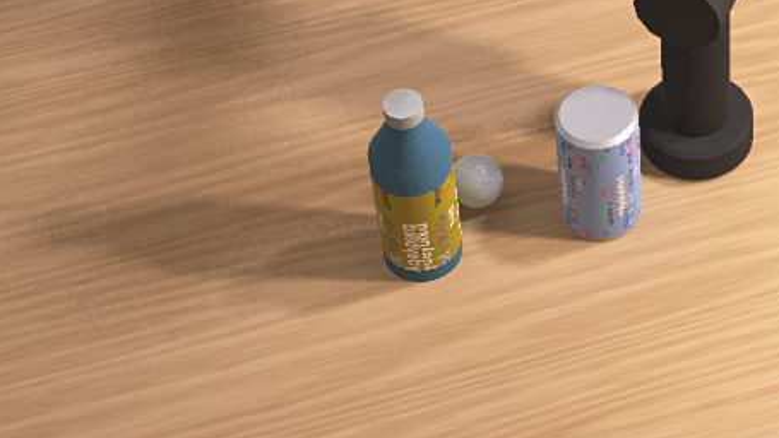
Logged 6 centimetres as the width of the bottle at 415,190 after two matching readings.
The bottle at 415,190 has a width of 6 centimetres.
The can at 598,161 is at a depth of 194 centimetres.
